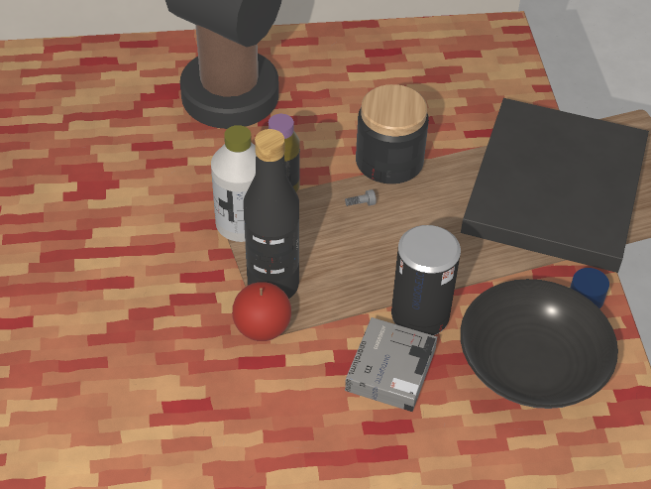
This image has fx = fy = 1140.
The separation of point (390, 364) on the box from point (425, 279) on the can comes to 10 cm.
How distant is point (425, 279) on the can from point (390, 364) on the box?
10 cm
